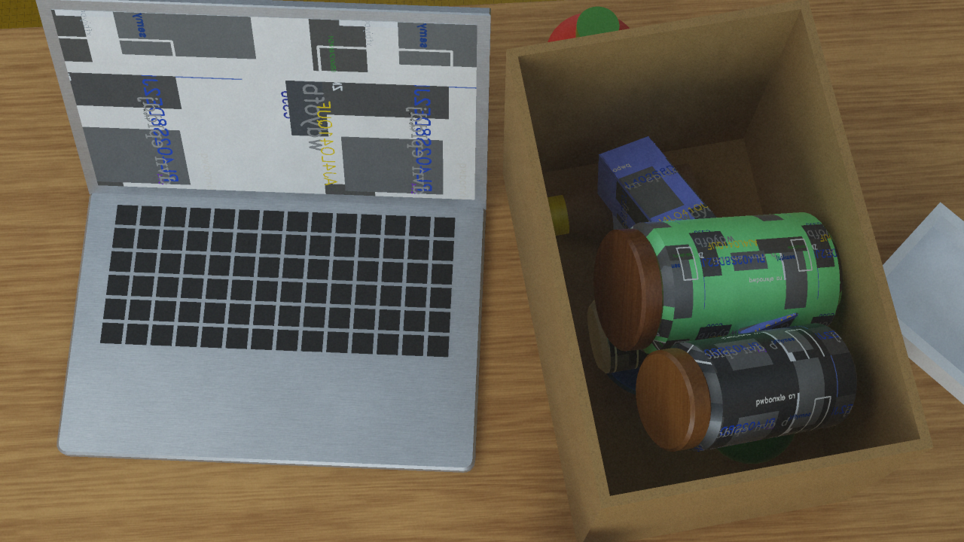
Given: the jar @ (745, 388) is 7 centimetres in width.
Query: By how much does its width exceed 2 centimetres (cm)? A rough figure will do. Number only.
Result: 5
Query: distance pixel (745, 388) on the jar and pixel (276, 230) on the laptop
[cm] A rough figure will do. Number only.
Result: 45
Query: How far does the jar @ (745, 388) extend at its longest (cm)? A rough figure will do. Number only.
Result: 15
